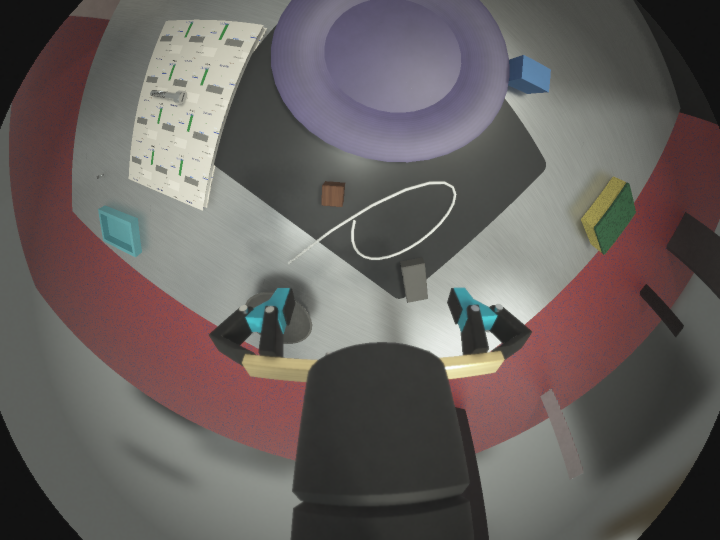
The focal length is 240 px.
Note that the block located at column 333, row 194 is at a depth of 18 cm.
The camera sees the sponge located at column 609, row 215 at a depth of 16 cm.
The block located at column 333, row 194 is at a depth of 18 cm.
